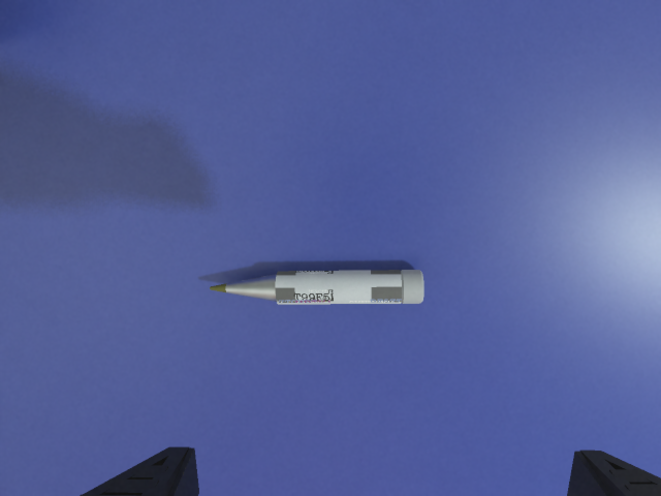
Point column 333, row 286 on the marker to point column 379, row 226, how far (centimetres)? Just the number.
3.9
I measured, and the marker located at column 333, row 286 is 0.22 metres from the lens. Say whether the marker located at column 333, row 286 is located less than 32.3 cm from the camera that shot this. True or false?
True.
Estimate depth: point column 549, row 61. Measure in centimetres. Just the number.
20
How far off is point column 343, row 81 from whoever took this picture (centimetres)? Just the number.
20.7
